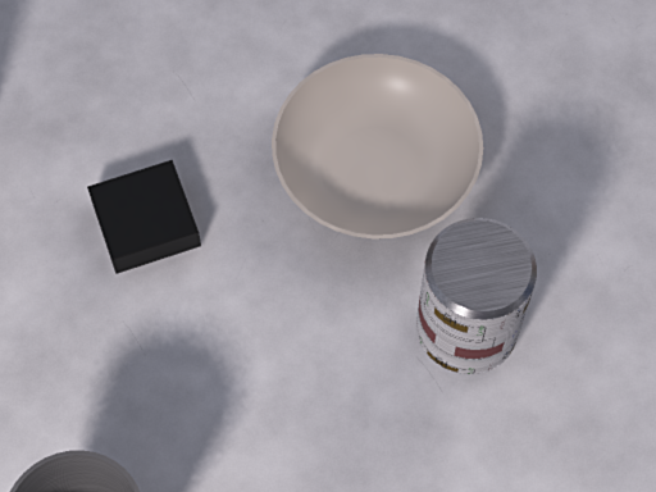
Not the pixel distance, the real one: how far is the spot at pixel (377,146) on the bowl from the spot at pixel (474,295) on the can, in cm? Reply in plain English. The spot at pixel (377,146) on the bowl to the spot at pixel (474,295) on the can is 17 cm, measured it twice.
In the real scene, the spot at pixel (377,146) on the bowl and the spot at pixel (474,295) on the can are separated by 17 cm, point to point.
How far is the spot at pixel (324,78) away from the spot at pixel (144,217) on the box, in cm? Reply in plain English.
A straight line from the spot at pixel (144,217) on the box to the spot at pixel (324,78) would be 14.4 cm long.
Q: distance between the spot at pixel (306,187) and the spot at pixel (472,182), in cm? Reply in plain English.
Straight-line distance, the spot at pixel (306,187) to the spot at pixel (472,182): 10.1 cm.
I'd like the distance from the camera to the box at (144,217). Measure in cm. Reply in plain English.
The box at (144,217) has a depth from the camera of 87 cm.
